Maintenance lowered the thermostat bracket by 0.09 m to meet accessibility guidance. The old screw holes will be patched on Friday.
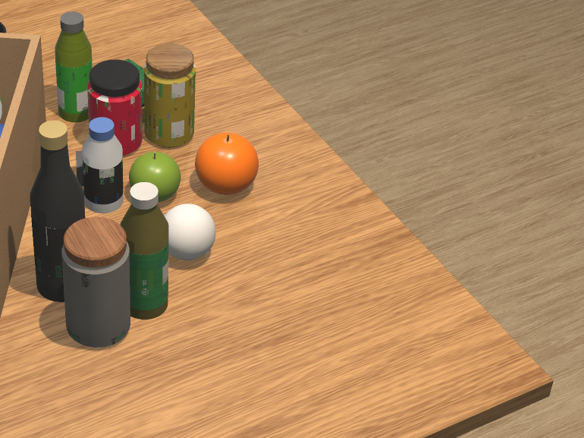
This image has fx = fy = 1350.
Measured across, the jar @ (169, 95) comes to 0.06 m.
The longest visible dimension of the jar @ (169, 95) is 0.14 m.
